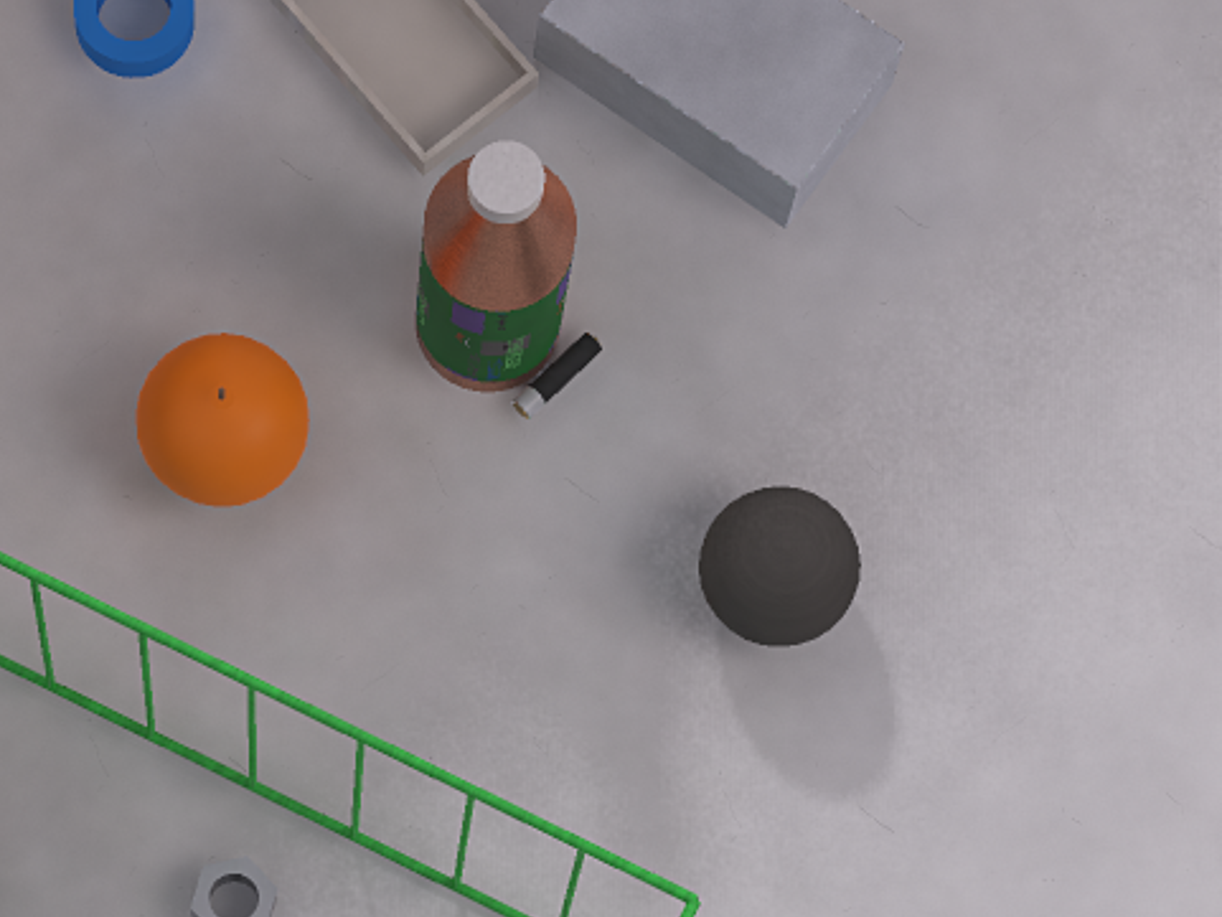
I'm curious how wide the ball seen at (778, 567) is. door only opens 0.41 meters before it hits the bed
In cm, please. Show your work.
Depth ≈ 221.1 cm
Opposite edges: (724, 622), (835, 510)
Span in pixels = √((835 - 724)² + (622 - 510)²) = 158 px
Focal length ≈ 5380 px
Real span = depth × span in pixels / focal length = 221.1 × 158 / 5380 = 6.5 cm
